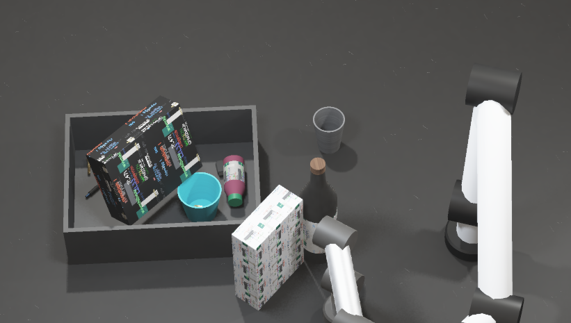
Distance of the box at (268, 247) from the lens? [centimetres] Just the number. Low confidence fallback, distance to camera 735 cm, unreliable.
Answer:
416
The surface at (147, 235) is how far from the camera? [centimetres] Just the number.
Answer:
429
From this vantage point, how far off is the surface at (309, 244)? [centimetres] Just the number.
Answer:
430
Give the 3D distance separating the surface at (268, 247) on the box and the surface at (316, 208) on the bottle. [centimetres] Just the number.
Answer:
13
